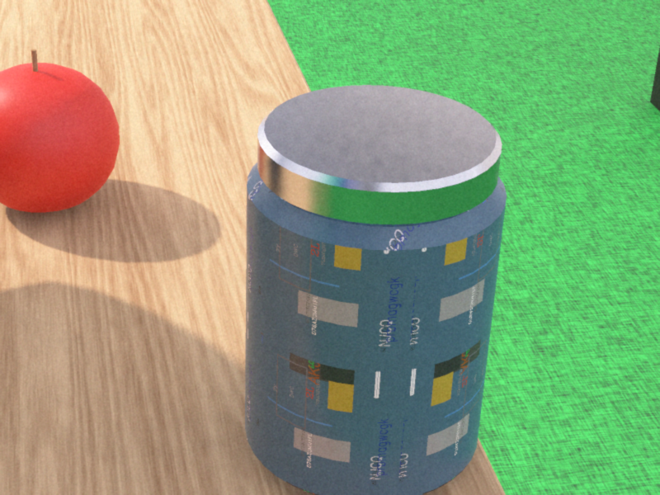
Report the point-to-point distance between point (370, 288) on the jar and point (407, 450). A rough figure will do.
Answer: 7 cm
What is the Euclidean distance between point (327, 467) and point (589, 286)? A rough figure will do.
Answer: 177 cm
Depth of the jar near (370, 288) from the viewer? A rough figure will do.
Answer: 40 cm
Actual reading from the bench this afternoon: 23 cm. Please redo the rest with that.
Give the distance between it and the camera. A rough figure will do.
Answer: 23 cm
